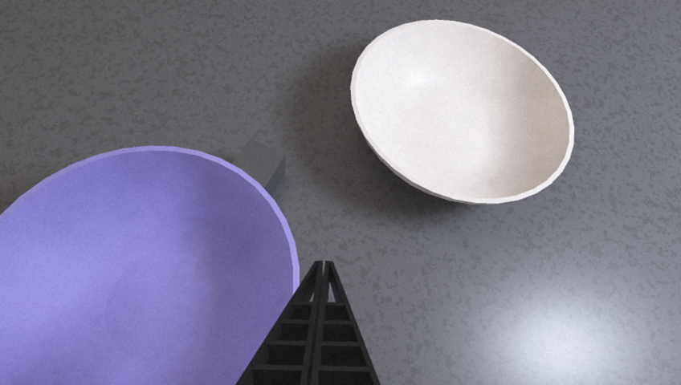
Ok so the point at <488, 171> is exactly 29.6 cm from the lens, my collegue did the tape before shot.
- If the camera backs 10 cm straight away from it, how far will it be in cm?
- That comes to 39.6 cm.
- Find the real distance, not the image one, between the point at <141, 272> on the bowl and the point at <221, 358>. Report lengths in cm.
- I get 6.9 cm.
